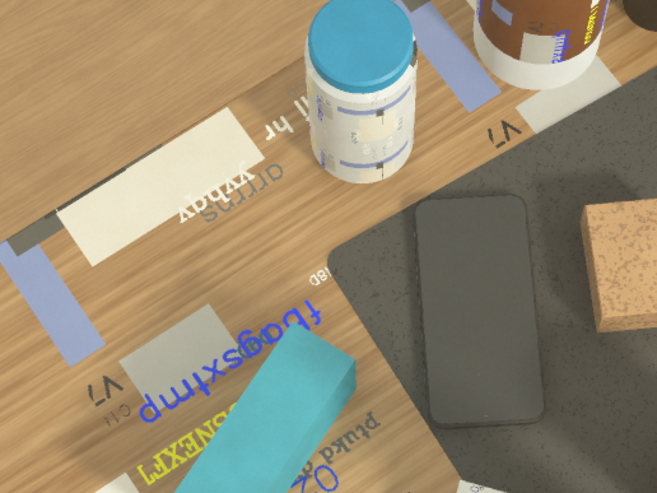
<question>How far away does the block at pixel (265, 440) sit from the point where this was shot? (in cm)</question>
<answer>Close to 121 cm.</answer>
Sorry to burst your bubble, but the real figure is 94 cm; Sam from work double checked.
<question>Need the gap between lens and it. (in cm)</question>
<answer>The camera is 94 cm from the block at pixel (265, 440).</answer>
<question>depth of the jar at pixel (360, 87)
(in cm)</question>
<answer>The camera is 93 cm from the jar at pixel (360, 87).</answer>
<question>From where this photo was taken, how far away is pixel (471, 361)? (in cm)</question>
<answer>99 cm.</answer>
